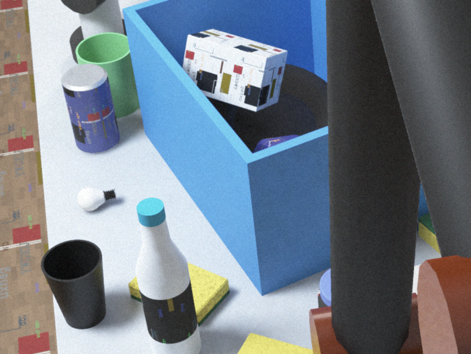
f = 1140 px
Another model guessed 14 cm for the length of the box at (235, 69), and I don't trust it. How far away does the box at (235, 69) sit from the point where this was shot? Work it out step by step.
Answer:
True size ≈ 13.8 cm
Endpoints: (184, 55), (280, 84)
Size in pixels = √((280 − 184)² + (84 − 55)²) = 100 px
Distance from the camera = focal length × true size / size in pixels = 1140 × 13.8 / 100 = 157.3 cm
